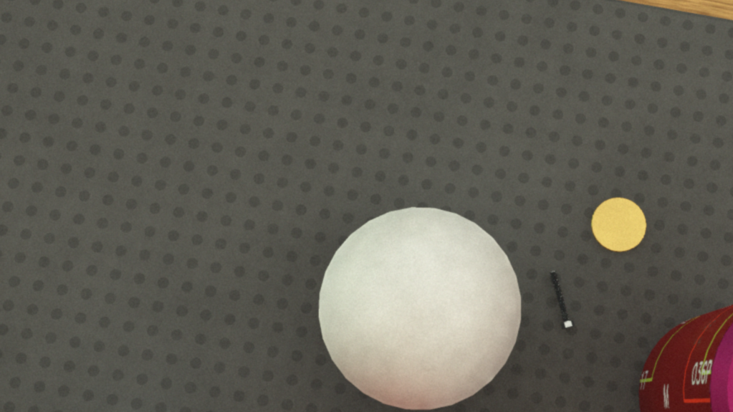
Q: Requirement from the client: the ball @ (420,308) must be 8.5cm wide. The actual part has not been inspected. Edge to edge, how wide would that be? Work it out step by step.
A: Distance from the camera ≈ 41.3 cm
Edges: (319, 308), (520, 308)
Size in the image = 520 - 319 = 201 px
Focal length ≈ 1160 px
Physical size = distance from the camera * size in the image / focal length = 41.3 * 201 / 1160 = 7.2 cm
